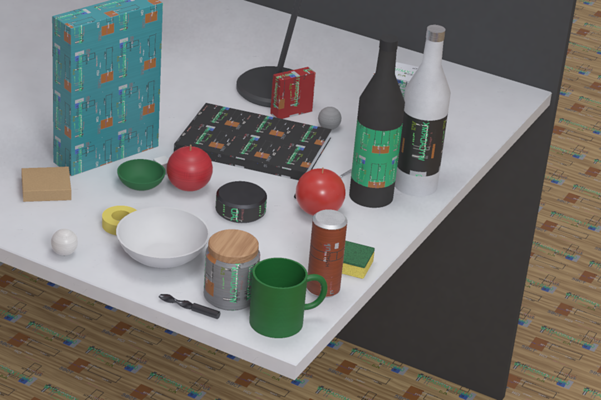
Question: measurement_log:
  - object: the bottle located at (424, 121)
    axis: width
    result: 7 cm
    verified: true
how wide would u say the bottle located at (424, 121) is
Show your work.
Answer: Physical span = 7.0 cm (your figure)
No estimate is needed, so the answer is 7.0 cm.
